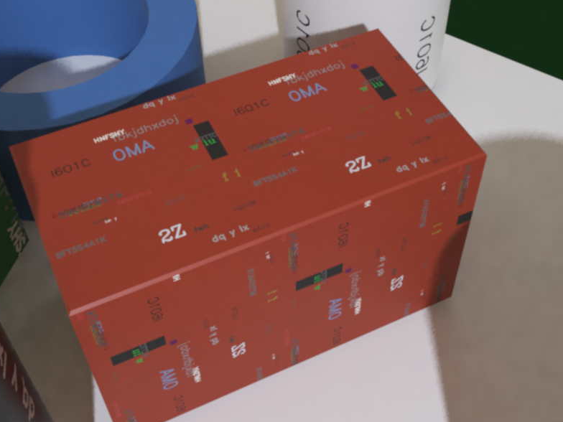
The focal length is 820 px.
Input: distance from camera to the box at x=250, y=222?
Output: 0.211 m.
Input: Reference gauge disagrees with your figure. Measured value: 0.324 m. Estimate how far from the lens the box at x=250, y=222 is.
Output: The stated value is 0.324 m.
